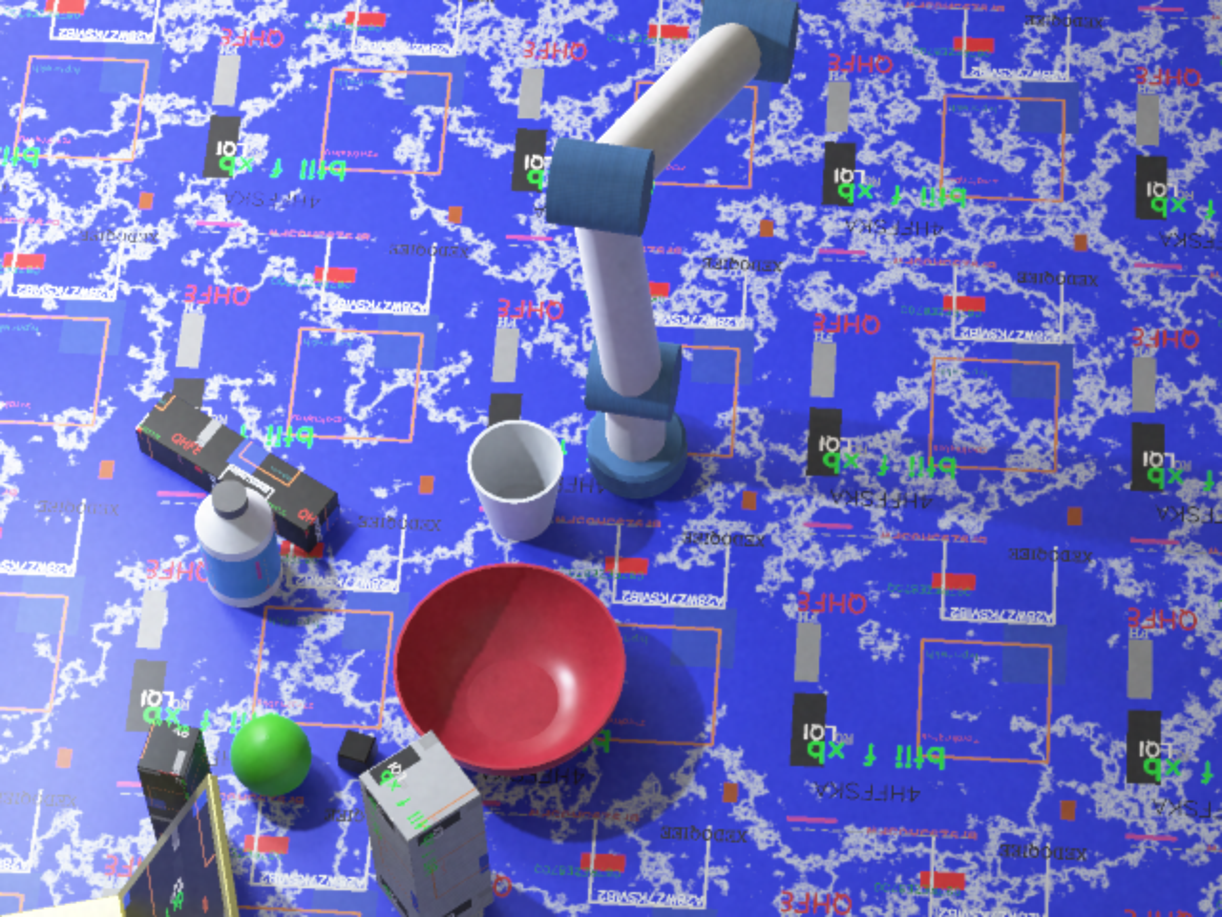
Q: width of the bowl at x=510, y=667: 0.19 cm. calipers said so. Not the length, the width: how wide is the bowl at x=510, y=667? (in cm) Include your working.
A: 0.19 cm can't be right, so I'll go by the picture.
Distance ≈ 370.5 cm
Edge pixels: (394, 669), (623, 669)
Span in pixels = 623 − 394 = 229 px
Focal length ≈ 4510 px
Physical span = distance × span in pixels / focal length = 370.5 × 229 / 4510 = 18.8 cm
